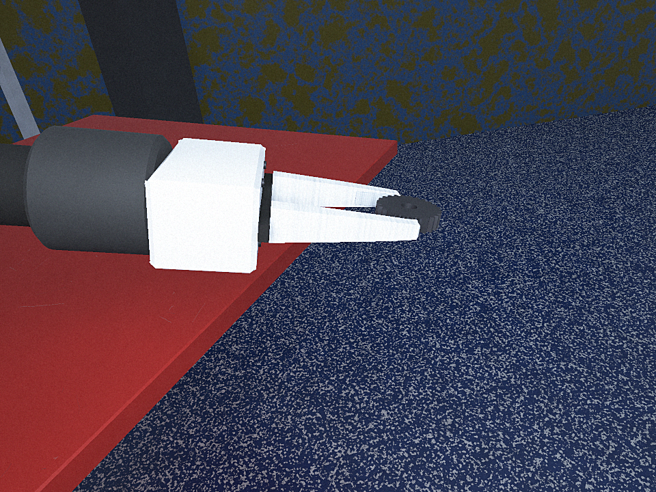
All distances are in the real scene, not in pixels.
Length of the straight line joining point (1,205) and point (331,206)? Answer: approx. 185 mm
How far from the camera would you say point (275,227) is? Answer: approx. 250 mm
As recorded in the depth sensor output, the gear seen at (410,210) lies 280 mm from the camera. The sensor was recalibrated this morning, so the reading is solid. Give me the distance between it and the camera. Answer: 280 mm
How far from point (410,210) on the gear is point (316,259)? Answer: approx. 1657 mm
